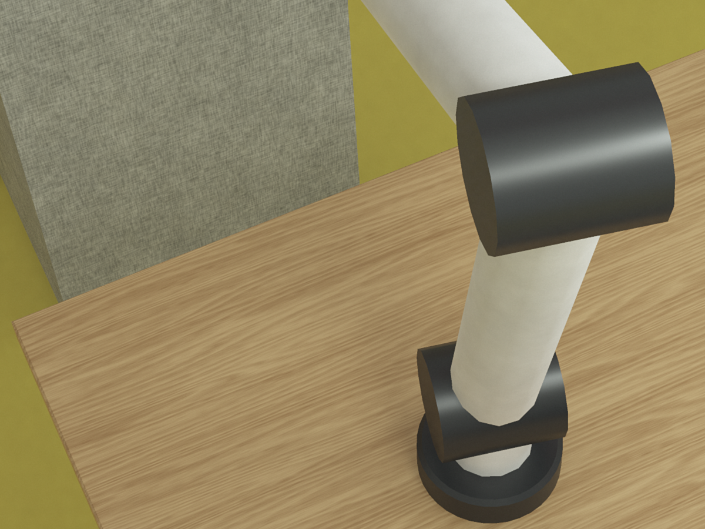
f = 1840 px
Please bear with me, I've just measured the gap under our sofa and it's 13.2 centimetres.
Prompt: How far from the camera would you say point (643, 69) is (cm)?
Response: 94.3

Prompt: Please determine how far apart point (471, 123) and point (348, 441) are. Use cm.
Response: 57.1

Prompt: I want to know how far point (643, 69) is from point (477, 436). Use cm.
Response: 44.9

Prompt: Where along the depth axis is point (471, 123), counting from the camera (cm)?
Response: 93.7

